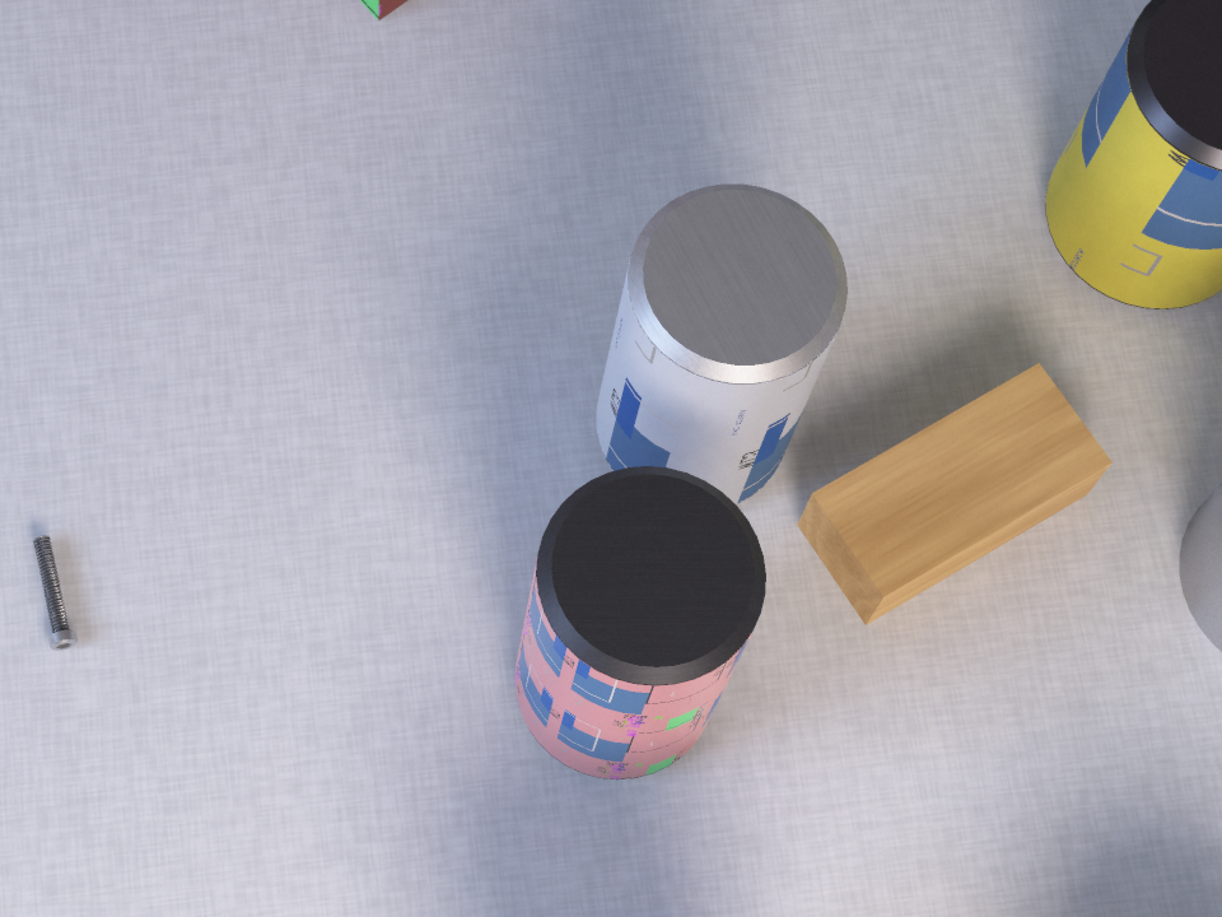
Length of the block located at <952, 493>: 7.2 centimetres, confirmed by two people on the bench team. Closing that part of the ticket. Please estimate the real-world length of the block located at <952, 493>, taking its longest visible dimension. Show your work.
Physical span ≈ 7.2 cm, as given
No estimate is needed, so the answer is 7.2 cm.
